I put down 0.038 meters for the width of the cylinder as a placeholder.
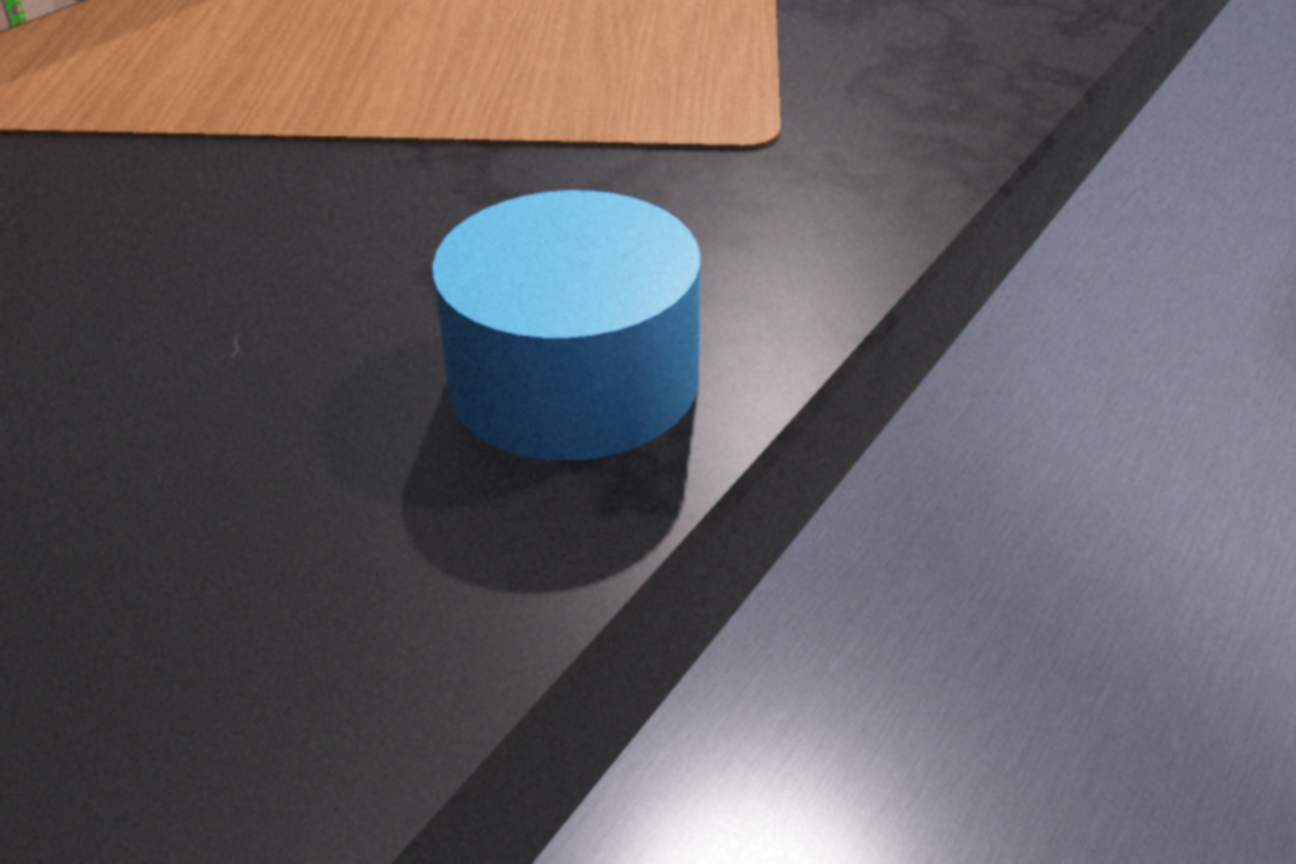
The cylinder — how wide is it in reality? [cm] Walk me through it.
Distance from the camera ≈ 22.3 cm
Edge pixels: (441, 325), (698, 325)
Size in pixels = 698 − 441 = 257 px
Focal length ≈ 1400 px
True size = distance from the camera × size in pixels / focal length = 22.3 × 257 / 1400 = 4.1 cm
